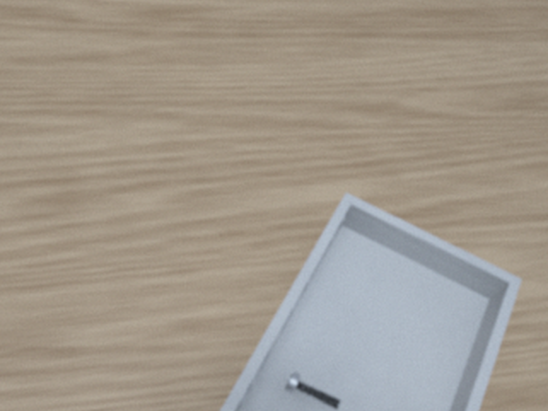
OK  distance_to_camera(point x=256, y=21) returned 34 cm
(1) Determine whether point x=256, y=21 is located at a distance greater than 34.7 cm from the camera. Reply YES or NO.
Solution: NO
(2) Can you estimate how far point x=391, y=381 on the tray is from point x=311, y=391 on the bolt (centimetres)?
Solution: Straight line: 3.8 cm.
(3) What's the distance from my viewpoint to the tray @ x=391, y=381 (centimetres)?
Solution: That's 21.6 cm.
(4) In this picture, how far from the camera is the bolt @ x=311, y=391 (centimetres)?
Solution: Depth: 20.4 cm.
